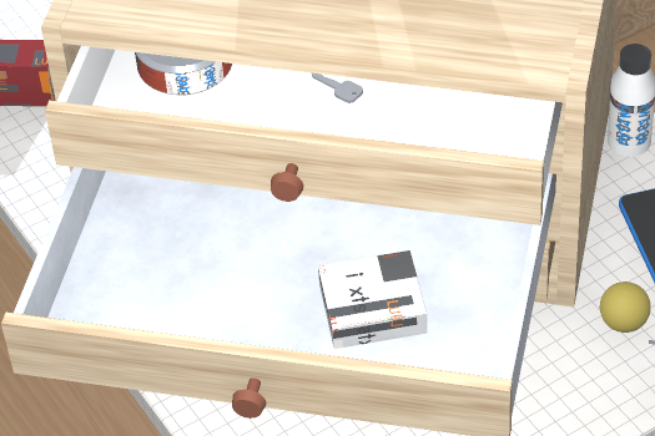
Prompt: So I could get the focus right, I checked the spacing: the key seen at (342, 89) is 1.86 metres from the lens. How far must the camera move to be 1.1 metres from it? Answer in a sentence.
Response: That would be 0.76 metres.

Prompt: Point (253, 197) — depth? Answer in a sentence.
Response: That's 1.9 metres.

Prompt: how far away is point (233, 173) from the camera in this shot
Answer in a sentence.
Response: The camera is 1.78 metres from point (233, 173).

